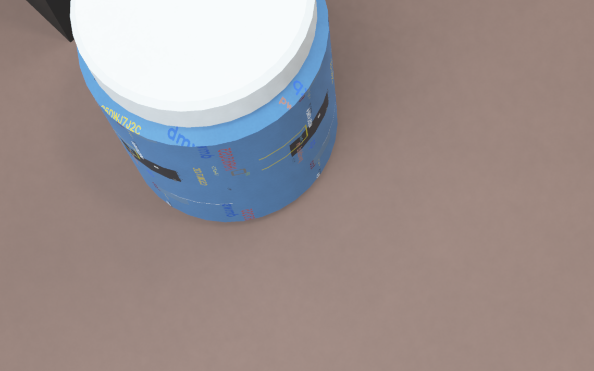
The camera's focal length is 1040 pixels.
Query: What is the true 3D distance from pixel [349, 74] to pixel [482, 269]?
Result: 88 mm
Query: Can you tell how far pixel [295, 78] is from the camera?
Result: 299 mm
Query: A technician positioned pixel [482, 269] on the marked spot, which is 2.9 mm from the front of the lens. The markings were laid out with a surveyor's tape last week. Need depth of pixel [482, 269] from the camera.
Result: That 2.9 mm doesn't fit this picture. I'd estimate 357 mm.
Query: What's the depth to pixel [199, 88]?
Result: 282 mm
